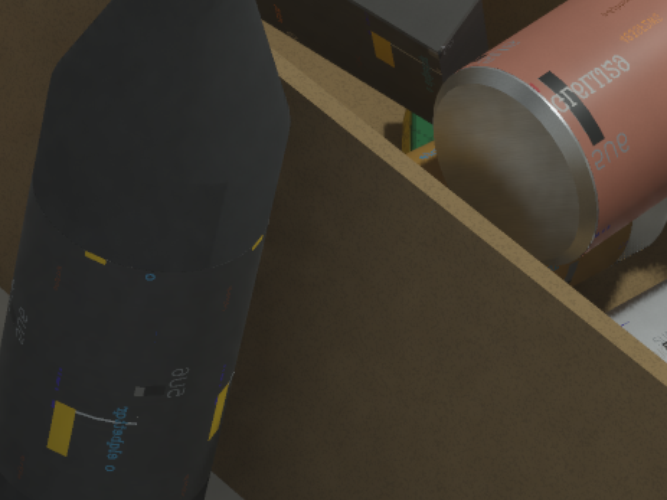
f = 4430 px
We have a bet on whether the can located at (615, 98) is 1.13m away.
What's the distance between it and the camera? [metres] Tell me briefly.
Looks like 1.45 meters.
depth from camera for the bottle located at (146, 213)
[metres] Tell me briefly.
Around 1.35 meters.
